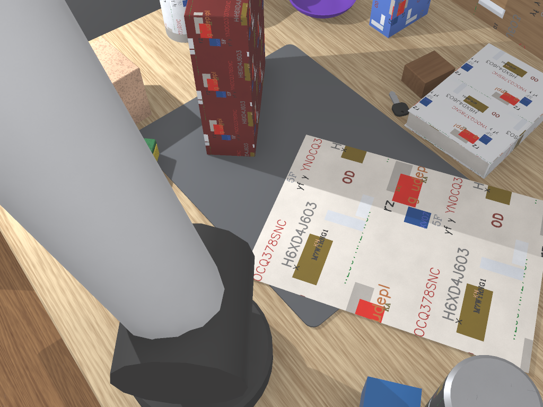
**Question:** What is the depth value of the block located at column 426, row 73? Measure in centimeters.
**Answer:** approx. 74.9 cm

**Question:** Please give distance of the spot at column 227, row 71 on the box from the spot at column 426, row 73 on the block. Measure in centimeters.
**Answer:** approx. 28.9 cm

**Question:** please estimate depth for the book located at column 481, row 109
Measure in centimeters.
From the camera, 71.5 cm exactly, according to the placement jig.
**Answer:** 71.5 cm

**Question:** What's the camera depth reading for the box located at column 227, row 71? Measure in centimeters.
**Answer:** approx. 59.8 cm

